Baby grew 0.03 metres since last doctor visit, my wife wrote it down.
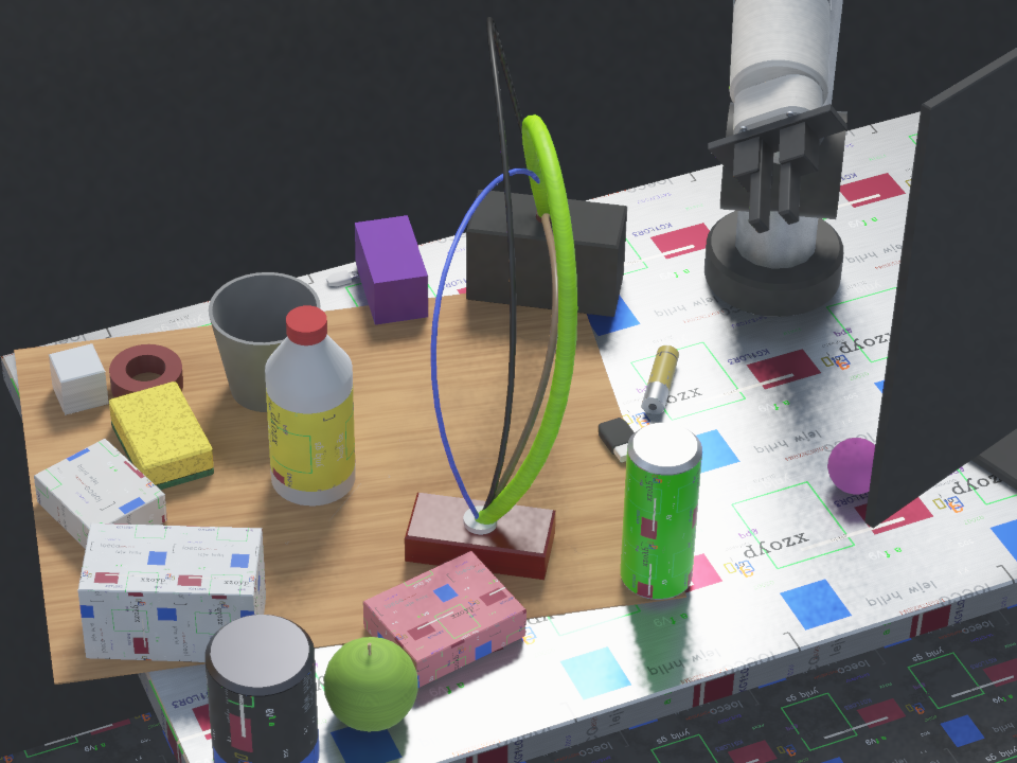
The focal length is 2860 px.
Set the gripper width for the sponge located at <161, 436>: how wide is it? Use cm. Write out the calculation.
Depth ≈ 219.3 cm
Edges: (126, 455), (195, 419)
Size in the image = √((195 - 126)² + (455 - 419)²) = 78 px
Real size = depth × size in the image / focal length = 219.3 × 78 / 2860 = 6.0 cm
